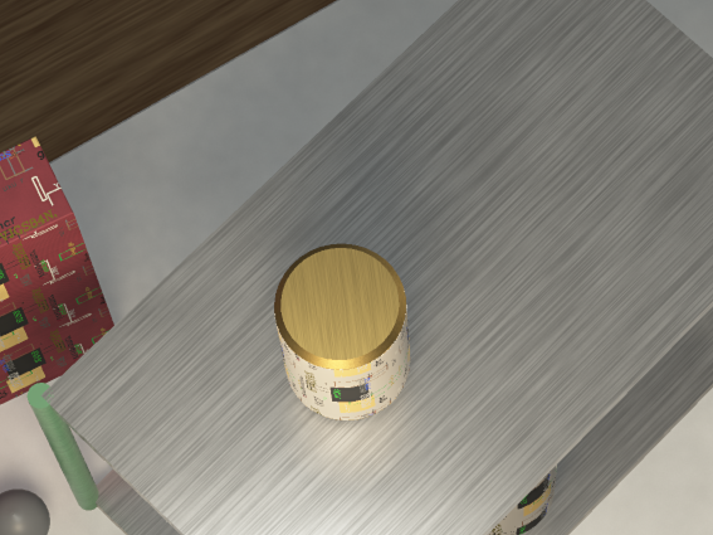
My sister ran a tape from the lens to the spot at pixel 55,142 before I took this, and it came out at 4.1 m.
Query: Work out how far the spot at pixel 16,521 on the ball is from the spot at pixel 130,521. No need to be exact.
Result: 0.1 m
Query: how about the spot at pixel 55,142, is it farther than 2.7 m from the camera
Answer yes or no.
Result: yes
